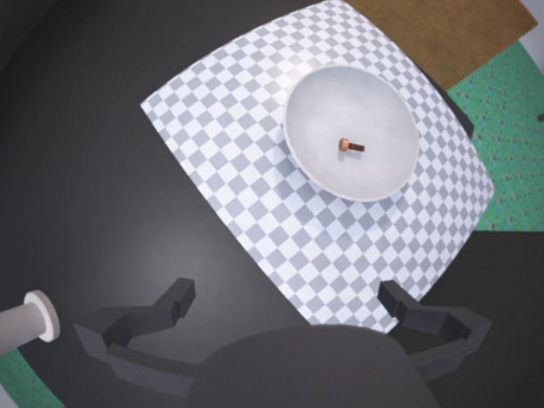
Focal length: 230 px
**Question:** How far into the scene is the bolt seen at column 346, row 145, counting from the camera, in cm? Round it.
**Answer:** 24 cm

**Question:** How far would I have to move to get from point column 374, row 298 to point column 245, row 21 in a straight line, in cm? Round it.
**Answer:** 42 cm

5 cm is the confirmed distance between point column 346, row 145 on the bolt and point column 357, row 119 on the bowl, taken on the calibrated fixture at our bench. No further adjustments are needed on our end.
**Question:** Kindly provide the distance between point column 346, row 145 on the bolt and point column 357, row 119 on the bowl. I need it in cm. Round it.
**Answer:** 5 cm

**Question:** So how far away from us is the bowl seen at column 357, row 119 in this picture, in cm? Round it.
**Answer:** 26 cm

